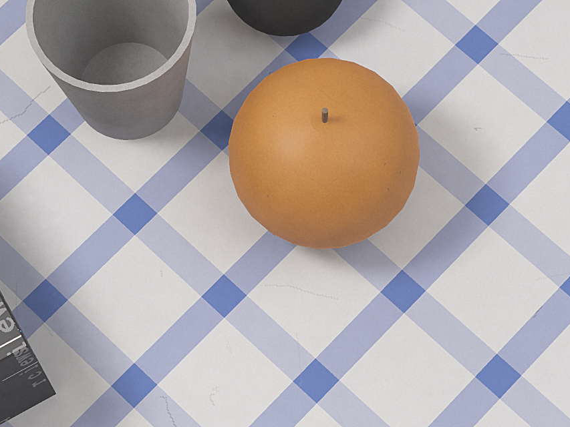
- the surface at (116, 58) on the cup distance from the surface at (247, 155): 10.8cm.
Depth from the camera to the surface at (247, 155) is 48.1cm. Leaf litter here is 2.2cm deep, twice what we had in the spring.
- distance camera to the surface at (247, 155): 48.1cm.
